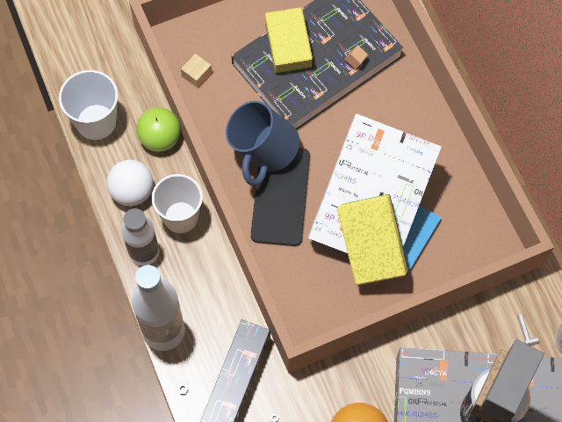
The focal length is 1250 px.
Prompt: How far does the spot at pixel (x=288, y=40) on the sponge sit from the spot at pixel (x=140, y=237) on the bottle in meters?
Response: about 0.4 metres

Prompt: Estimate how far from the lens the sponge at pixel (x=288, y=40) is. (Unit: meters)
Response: about 1.8 metres

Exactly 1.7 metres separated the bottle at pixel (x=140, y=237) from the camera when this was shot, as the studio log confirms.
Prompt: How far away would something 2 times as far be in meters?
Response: 3.4 metres

